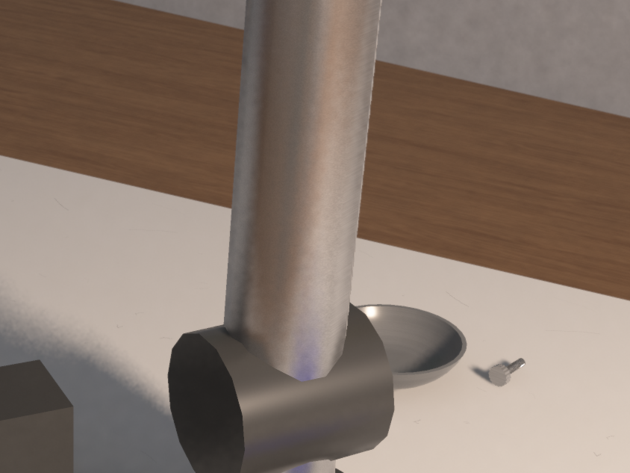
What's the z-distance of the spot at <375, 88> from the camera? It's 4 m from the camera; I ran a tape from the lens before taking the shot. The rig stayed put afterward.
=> 4 m.
